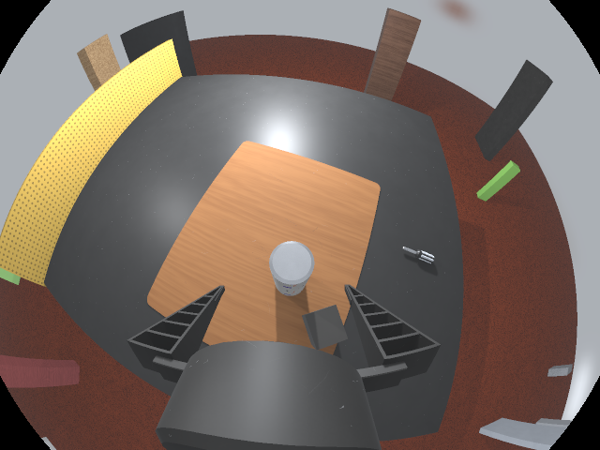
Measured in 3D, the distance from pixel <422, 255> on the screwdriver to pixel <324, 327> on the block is 256 mm.
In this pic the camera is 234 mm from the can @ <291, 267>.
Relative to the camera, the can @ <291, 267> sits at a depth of 234 mm.
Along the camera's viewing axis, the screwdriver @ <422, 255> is 376 mm out.
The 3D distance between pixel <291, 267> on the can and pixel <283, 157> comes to 324 mm.
